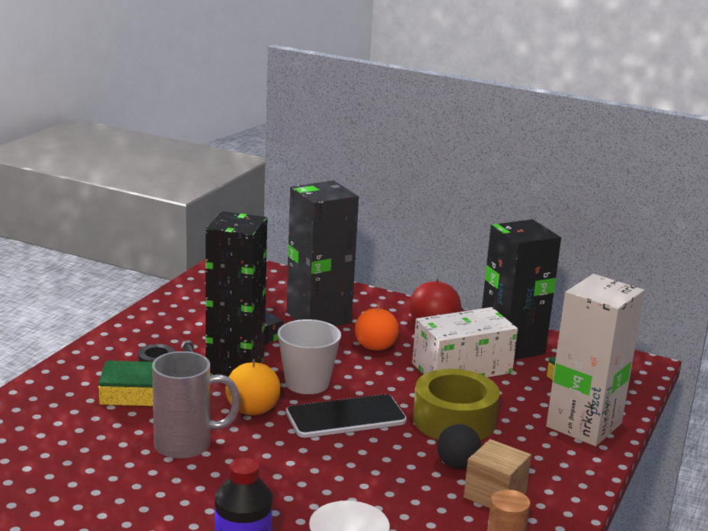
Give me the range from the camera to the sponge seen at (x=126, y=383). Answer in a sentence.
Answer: Measured from the camera, the sponge seen at (x=126, y=383) is 1.51 m away.
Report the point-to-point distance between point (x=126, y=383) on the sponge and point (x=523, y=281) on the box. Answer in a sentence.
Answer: From point (x=126, y=383) on the sponge to point (x=523, y=281) on the box it is 0.57 m.
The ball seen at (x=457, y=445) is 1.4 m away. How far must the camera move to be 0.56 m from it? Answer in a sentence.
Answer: That comes to 0.84 m.
